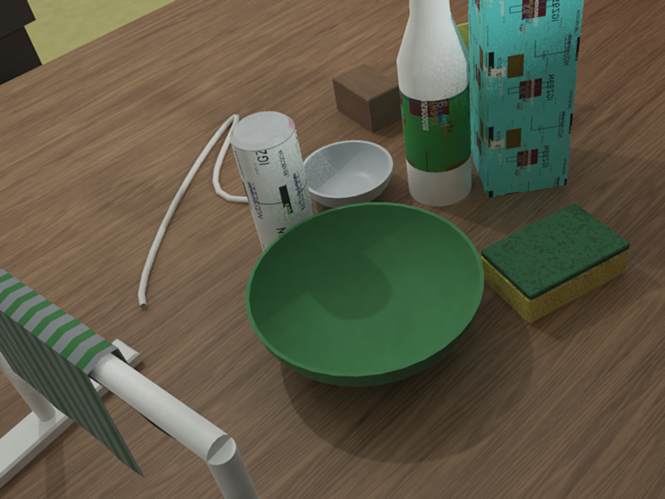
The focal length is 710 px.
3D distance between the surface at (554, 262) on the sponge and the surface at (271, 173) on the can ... 23.1 centimetres
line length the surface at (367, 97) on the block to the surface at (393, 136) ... 5 centimetres
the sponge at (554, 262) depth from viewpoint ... 54.9 centimetres
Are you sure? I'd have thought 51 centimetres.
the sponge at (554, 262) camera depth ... 54.9 centimetres
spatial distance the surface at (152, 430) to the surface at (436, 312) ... 23.5 centimetres
